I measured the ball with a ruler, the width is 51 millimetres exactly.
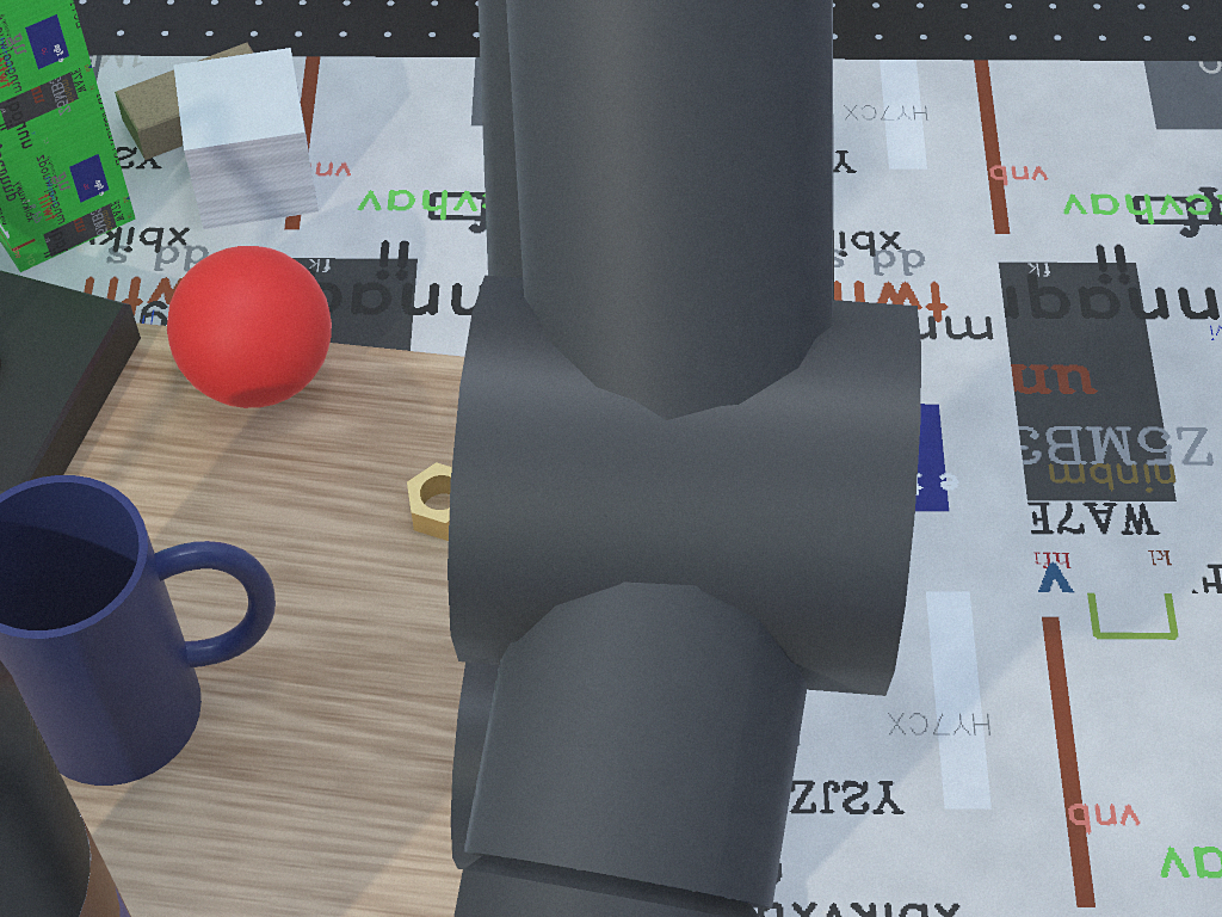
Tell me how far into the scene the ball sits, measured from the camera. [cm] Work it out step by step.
Real size: about 5.1 cm (your figure)
Endpoints: (167, 327), (331, 327)
Apparent size = 331 - 167 = 164 px
Focal length: about 2110 px
Depth = focal length * real size / apparent size = 2110 * 5.1 / 164 = 65.6 cm
